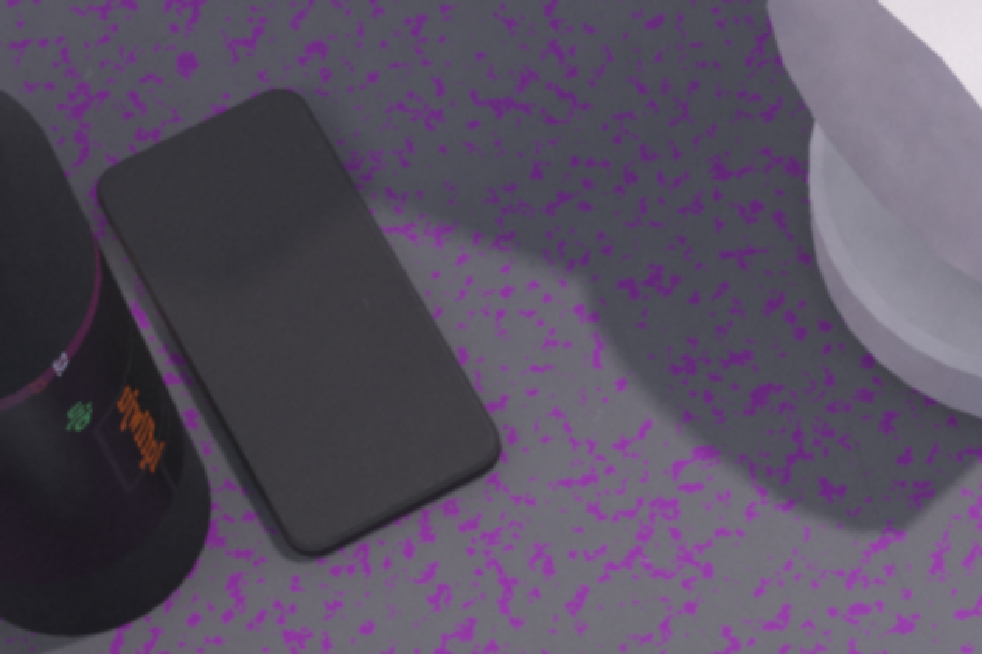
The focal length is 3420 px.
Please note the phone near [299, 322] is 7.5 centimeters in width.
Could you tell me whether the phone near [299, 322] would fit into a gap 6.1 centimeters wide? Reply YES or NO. NO
